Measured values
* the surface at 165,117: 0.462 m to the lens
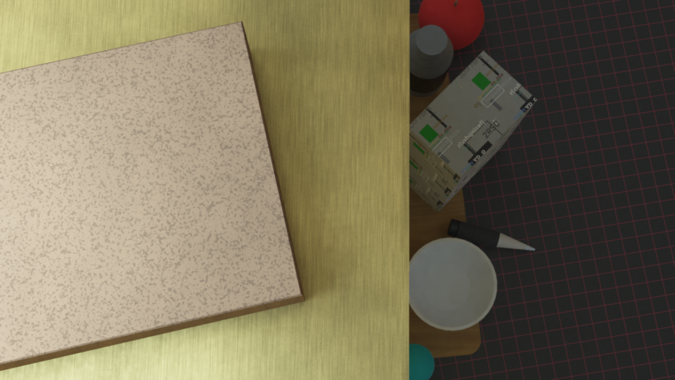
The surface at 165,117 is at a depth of 0.462 m.
